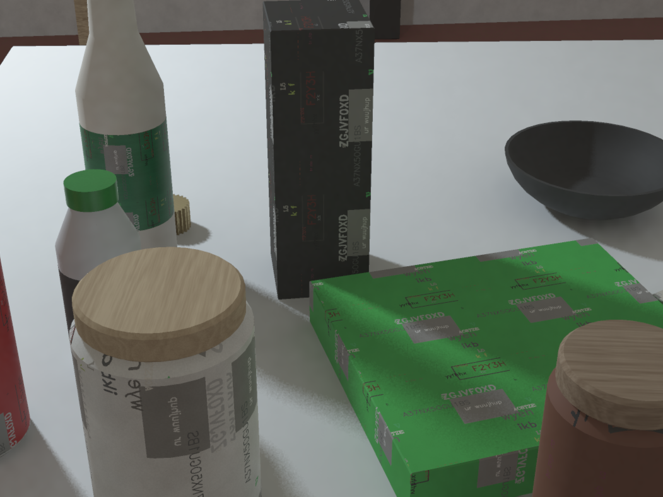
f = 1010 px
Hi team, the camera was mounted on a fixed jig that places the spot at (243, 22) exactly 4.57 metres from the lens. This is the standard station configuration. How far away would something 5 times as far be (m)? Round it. 22.85 metres
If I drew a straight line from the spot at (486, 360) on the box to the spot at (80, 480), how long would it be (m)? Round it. approx. 0.28 metres
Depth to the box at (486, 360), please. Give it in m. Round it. approx. 0.71 metres
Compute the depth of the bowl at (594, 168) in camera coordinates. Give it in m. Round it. approx. 1.05 metres
